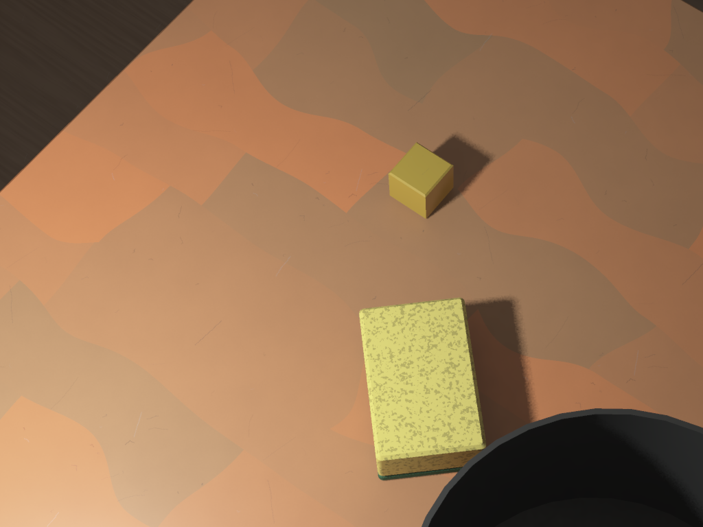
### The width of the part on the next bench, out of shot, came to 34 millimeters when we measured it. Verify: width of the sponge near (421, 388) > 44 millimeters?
yes

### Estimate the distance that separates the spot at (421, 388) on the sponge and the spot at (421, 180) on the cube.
approximately 136 millimeters

